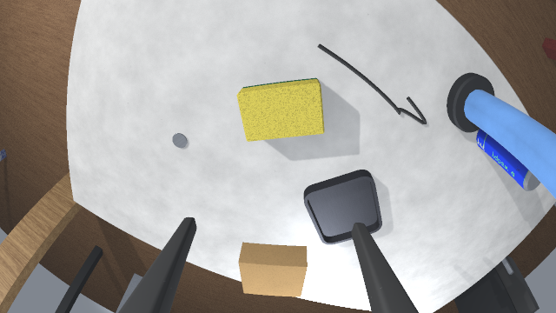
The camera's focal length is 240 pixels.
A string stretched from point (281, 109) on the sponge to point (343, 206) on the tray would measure 20.2 cm.
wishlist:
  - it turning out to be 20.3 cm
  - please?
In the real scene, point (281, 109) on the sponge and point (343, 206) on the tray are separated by 20.2 cm, point to point.
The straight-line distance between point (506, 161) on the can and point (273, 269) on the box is 42.4 cm.
